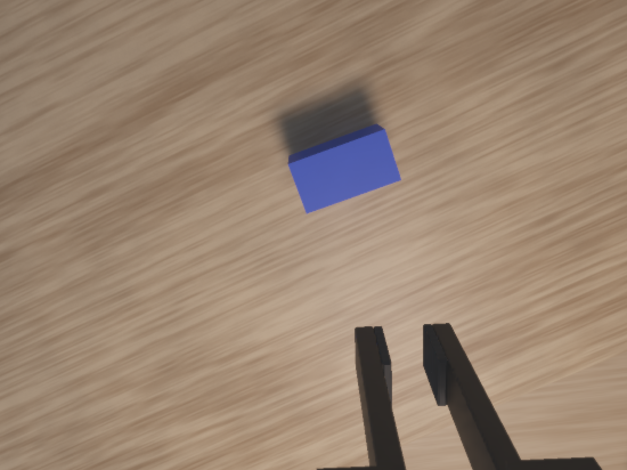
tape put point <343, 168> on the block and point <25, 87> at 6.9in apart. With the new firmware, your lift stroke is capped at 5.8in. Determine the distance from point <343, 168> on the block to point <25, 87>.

6.9in

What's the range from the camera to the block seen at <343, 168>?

11.2in

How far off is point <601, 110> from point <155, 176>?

9.9in

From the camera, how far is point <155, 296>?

13.2in

